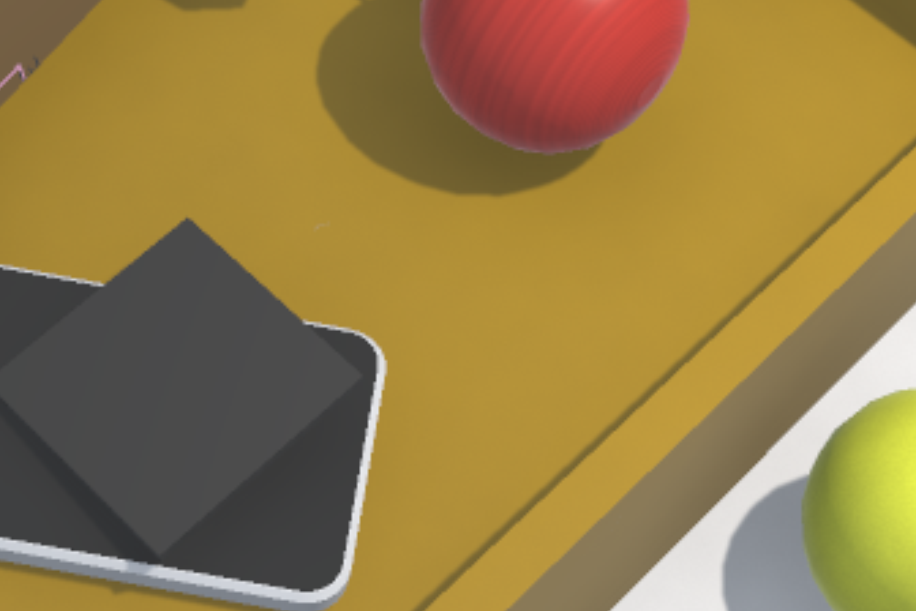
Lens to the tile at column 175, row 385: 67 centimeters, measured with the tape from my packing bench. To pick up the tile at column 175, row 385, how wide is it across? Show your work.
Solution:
Distance ≈ 67.0 cm (as stated)
Edges: (73, 471), (272, 296)
Size in the image = √((272 - 73)² + (471 - 296)²) = 265 px
Focal length ≈ 2470 px
Real size = distance · size in the image / focal length = 67.0 · 265 / 2470 = 7.2 cm
